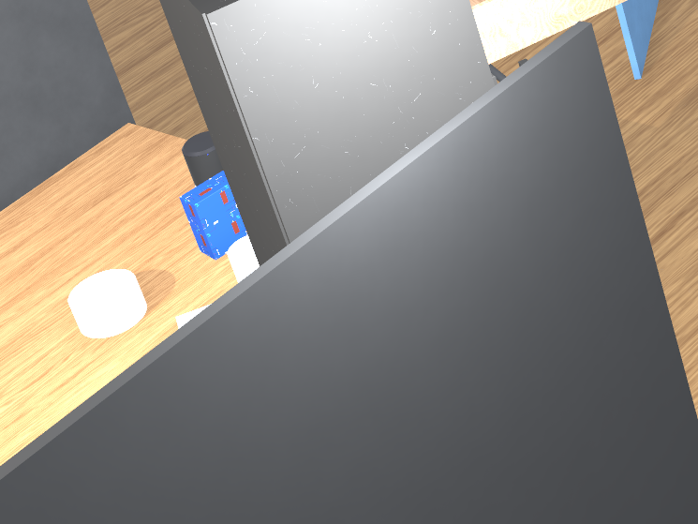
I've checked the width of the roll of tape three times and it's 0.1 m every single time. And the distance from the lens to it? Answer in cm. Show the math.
True span ≈ 10.0 cm, as given
Opposite edges: (74, 317), (140, 289)
Span in pixels = √((140 − 74)² + (317 − 289)²) = 72 px
Focal length ≈ 2320 px
Distance from the camera = focal length × true span ÷ span in pixels = 2320 × 10.0 ÷ 72 = 322.2 cm
